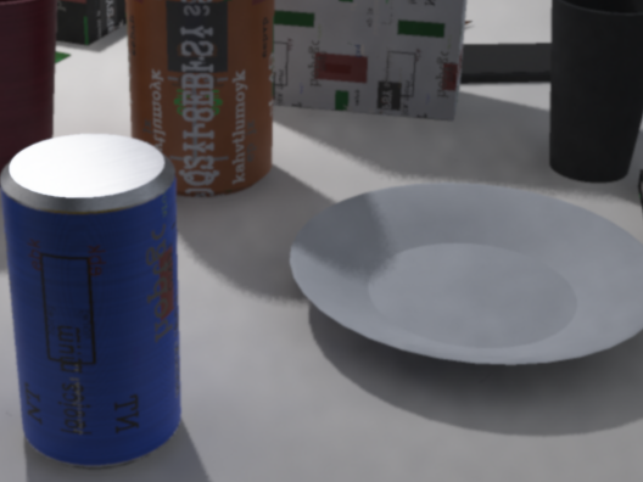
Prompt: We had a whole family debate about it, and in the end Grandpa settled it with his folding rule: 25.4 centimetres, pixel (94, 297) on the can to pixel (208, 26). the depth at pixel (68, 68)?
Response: Approx. 91.2 centimetres.

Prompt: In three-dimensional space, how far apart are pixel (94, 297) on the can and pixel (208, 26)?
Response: 25.4 centimetres.

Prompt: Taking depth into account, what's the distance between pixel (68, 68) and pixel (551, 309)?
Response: Approx. 45.3 centimetres.

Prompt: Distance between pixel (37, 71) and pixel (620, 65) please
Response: Approx. 33.6 centimetres.

